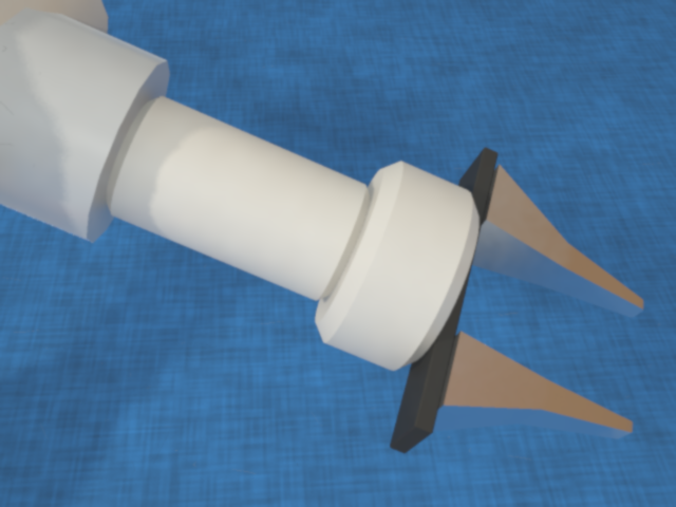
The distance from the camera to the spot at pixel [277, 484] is 0.59m.
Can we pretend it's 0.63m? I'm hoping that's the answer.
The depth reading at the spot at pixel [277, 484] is 0.59m.
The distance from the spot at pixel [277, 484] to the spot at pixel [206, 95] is 0.505m.
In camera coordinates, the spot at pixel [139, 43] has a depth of 1.019m.
